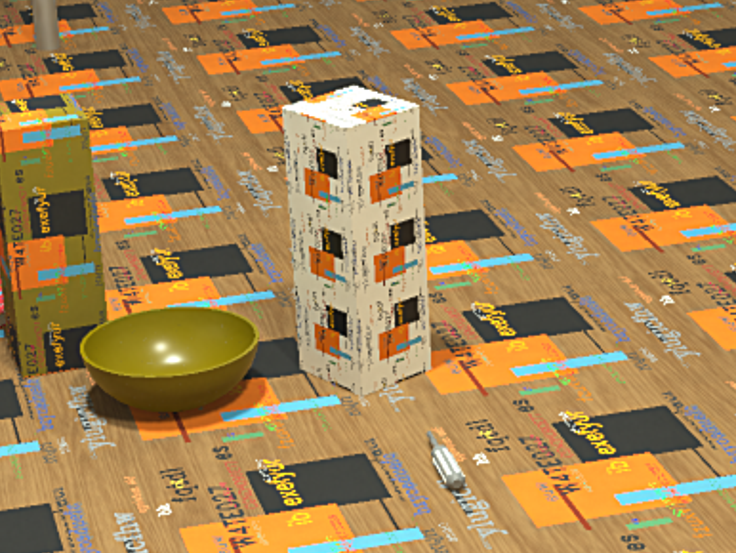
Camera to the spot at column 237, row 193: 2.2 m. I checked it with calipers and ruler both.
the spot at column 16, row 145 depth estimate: 1.8 m
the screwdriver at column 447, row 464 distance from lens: 1.6 m
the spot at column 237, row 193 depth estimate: 2.2 m
